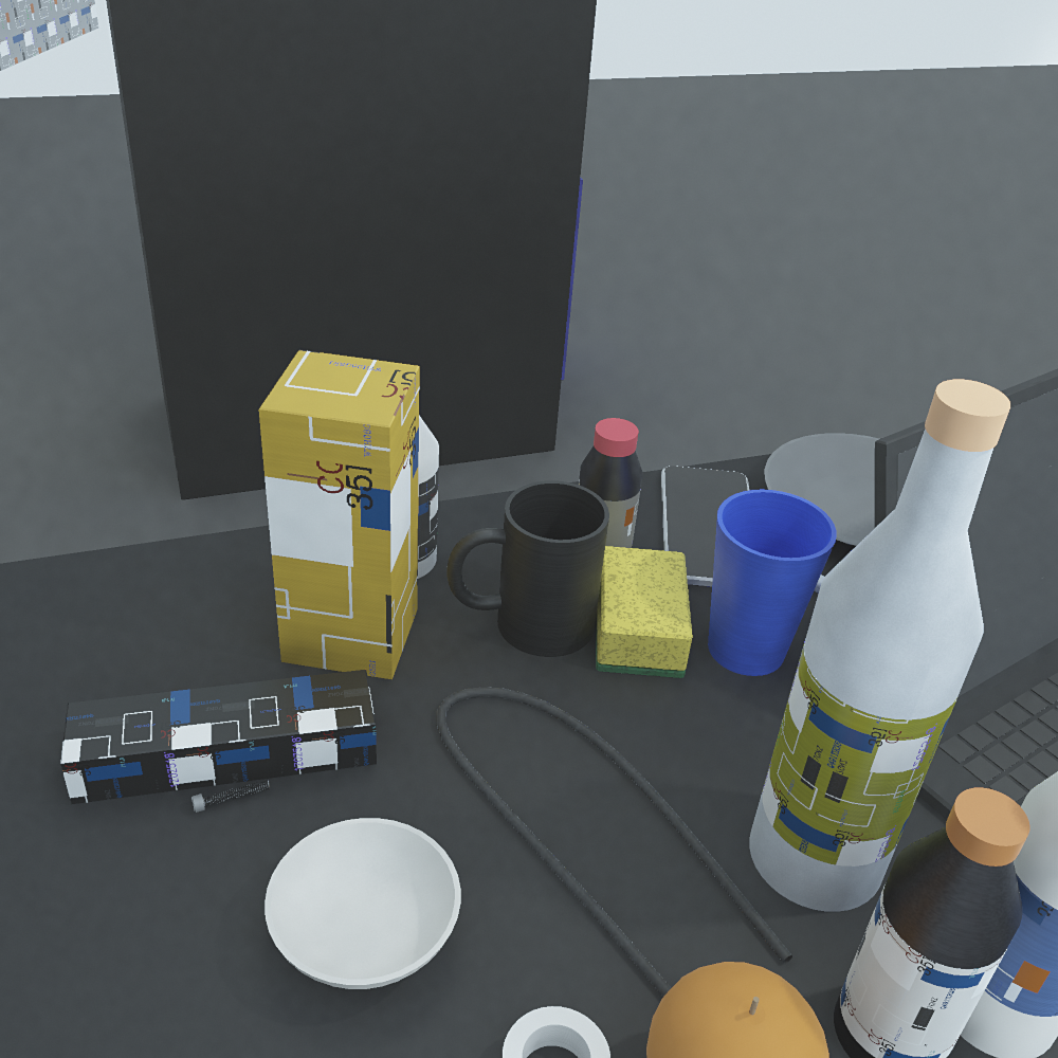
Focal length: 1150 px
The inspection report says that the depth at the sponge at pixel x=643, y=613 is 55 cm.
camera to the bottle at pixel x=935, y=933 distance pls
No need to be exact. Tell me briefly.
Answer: 35 cm from the camera.
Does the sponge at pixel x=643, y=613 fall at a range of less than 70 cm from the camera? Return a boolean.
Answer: true
